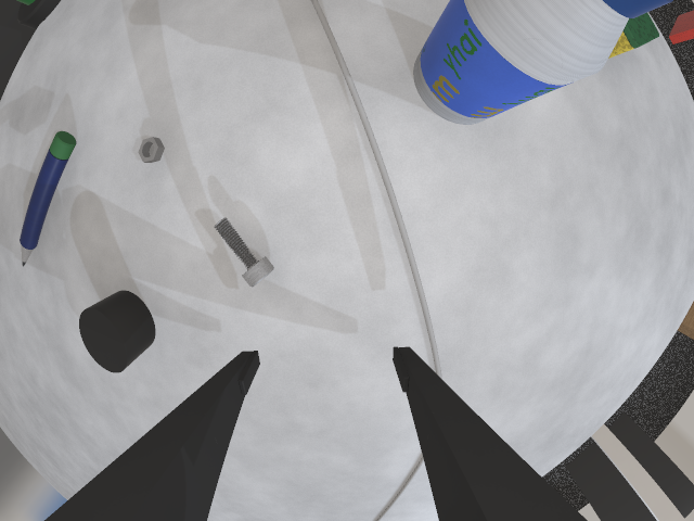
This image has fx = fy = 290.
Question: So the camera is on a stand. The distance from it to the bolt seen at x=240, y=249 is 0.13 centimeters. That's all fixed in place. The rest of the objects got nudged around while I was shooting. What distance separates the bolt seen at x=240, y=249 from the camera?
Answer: About 12.9 centimeters, going by the photo. Is 0.13 centimeters a typo?

